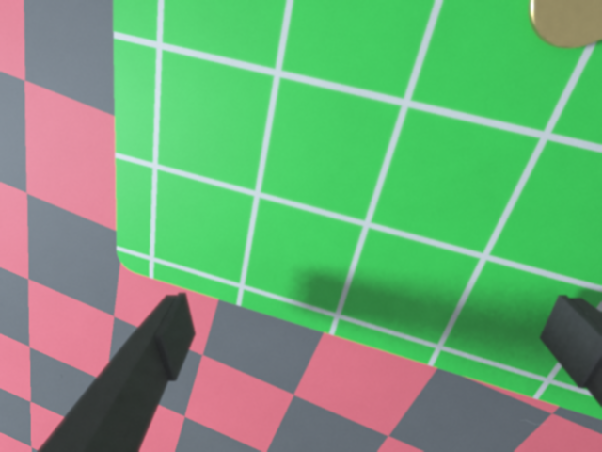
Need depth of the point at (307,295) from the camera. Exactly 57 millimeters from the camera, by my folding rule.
57 millimeters.
